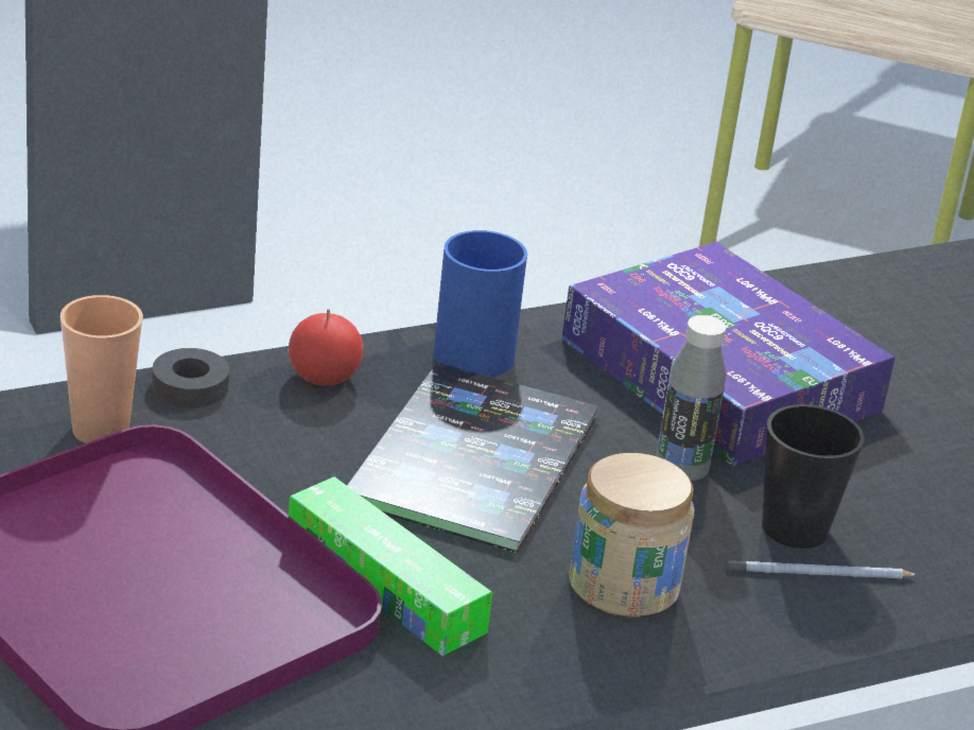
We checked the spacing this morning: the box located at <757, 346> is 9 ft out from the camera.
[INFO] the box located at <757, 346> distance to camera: 9 ft
